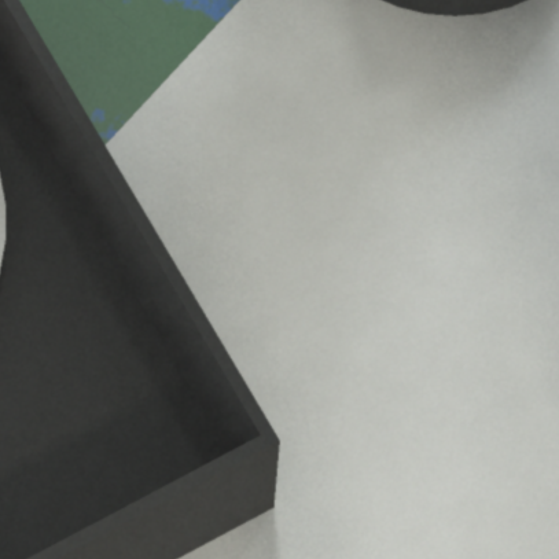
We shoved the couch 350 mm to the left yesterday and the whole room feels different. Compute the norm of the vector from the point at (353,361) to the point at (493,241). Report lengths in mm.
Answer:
The Euclidean distance from the point at (353,361) to the point at (493,241) measures 67 mm.
